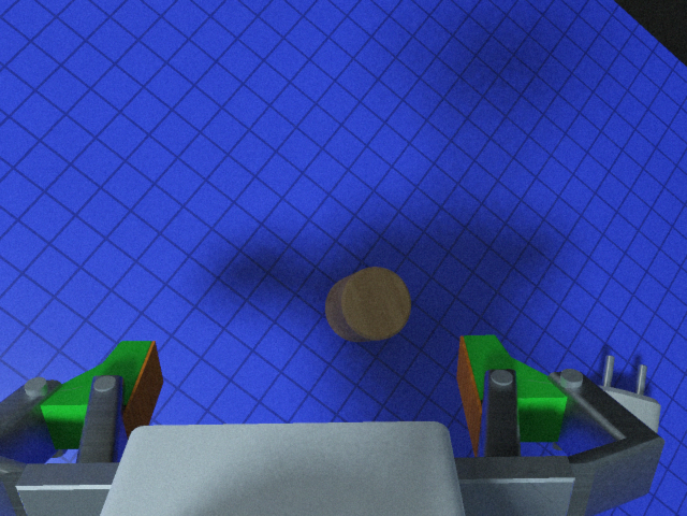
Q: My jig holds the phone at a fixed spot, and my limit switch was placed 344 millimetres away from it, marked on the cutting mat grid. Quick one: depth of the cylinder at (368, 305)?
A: About 274 millimetres
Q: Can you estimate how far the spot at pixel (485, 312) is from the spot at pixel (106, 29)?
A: About 221 millimetres
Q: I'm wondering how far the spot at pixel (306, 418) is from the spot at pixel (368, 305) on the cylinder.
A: About 61 millimetres
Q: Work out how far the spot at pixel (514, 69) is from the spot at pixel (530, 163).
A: About 52 millimetres
